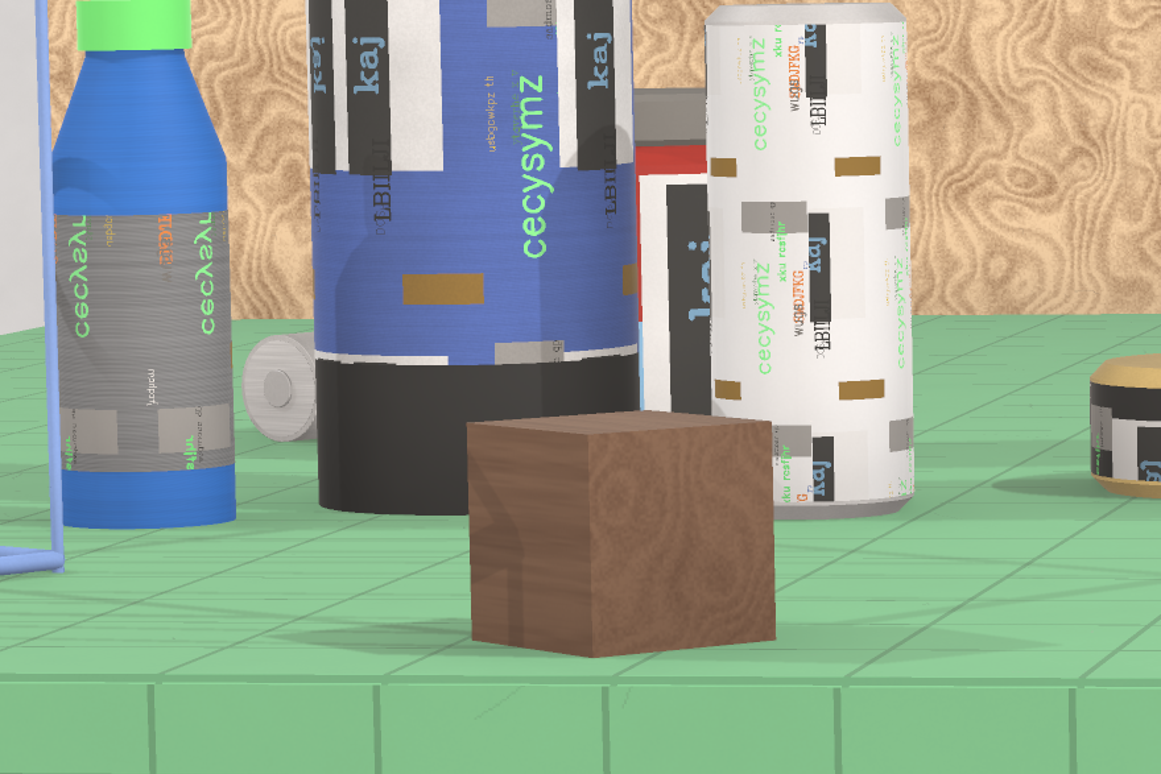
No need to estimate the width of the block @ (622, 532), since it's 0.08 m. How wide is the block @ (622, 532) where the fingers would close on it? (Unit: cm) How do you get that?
True span = 8.0 cm (your figure)
No estimate is needed, so the answer is 8.0 cm.
